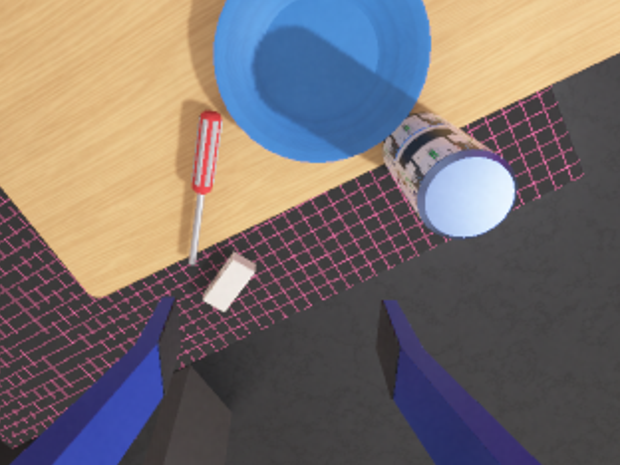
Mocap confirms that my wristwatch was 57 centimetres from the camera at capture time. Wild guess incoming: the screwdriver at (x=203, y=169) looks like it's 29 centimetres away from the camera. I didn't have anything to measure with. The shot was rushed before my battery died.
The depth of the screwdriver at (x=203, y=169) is 38.6 centimetres.
